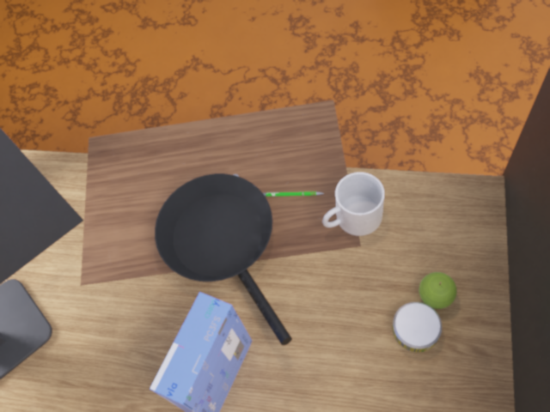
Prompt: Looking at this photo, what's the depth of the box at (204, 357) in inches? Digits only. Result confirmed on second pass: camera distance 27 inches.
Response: 27

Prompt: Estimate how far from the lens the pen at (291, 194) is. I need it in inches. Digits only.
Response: 37.6

